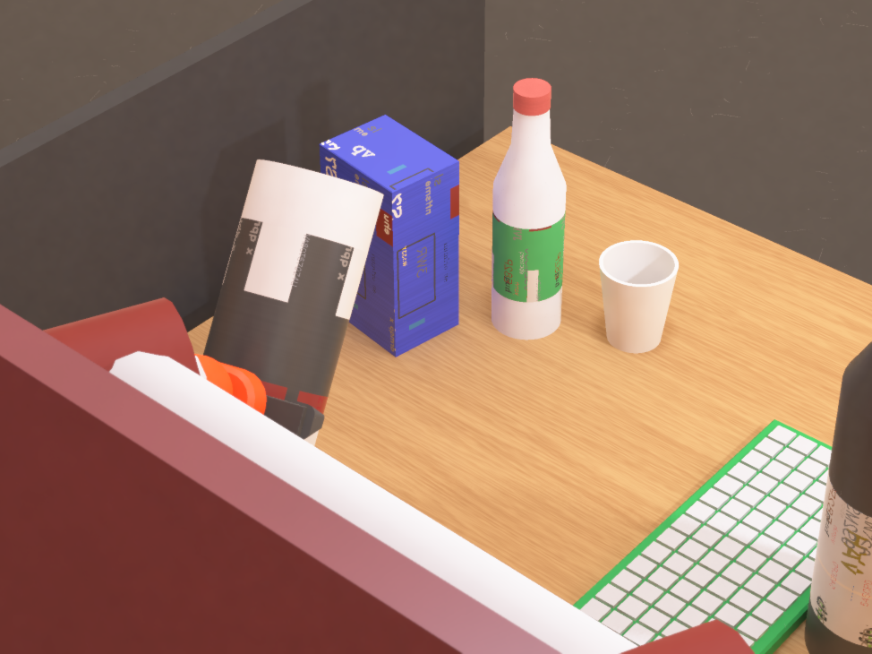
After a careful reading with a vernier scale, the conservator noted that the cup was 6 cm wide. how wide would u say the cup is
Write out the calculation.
Real size = 6.0 cm (given)
Answer: 6.0 cm
